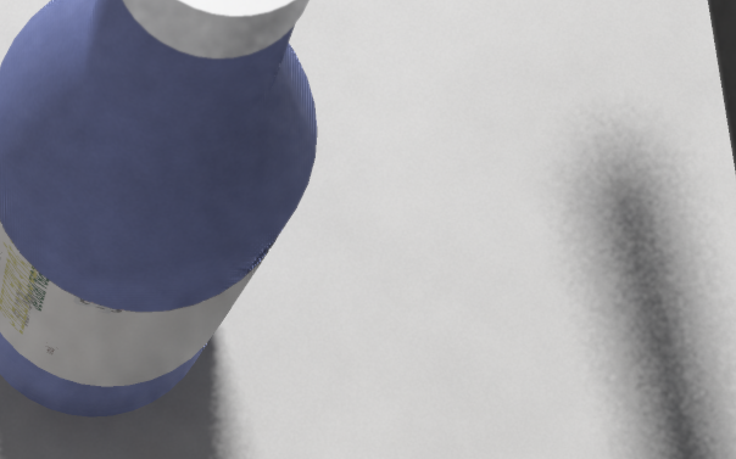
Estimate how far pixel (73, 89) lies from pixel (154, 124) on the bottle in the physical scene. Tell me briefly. approx 1.9cm
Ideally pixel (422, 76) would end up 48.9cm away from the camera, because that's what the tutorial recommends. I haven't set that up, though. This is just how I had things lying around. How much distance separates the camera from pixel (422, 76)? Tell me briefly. Estimated at 53.5cm.
